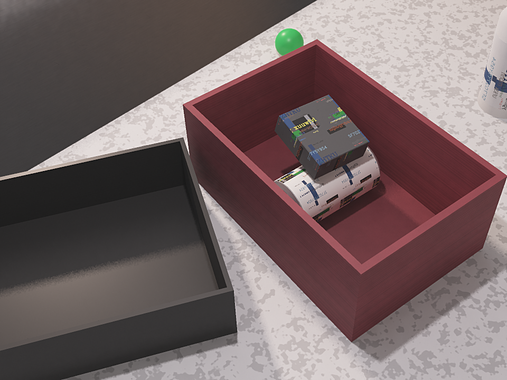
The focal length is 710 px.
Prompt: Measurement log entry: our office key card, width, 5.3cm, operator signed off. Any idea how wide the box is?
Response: Around 7.8cm.

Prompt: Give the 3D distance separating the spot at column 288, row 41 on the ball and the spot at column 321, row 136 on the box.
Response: Around 28.4cm.

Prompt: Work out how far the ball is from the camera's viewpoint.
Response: Around 102.6cm.

